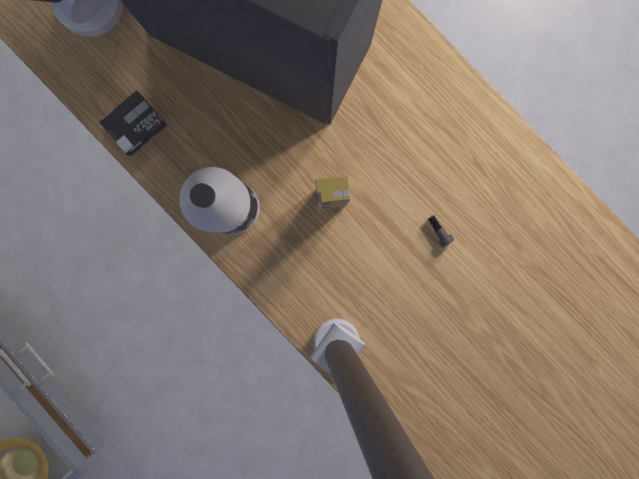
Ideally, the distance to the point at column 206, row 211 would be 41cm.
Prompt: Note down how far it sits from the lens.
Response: about 85cm

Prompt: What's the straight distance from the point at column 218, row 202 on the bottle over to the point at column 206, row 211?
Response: about 1.9cm

